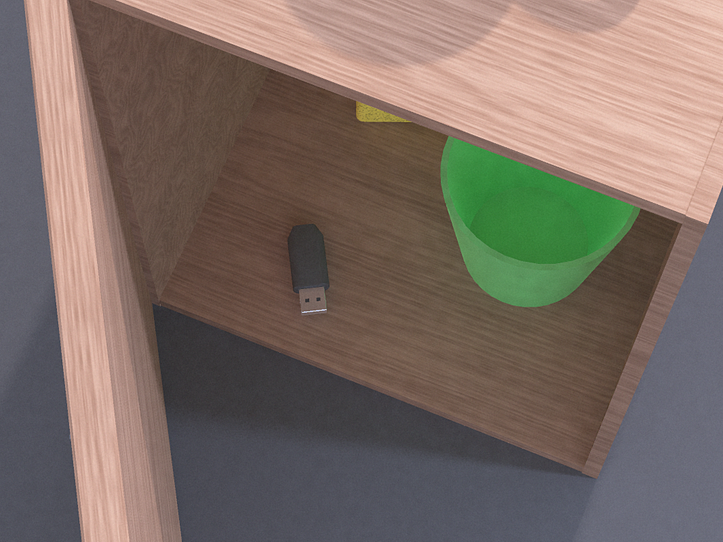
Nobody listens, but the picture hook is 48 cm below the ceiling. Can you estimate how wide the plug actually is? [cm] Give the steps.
Depth ≈ 94.0 cm
Endpoints: (291, 271), (327, 267)
Size in pixels = √((327 - 291)² + (271 - 267)²) = 36 px
Focal length ≈ 1990 px
Physical size = depth · size in pixels / focal length = 94.0 · 36 / 1990 = 1.7 cm
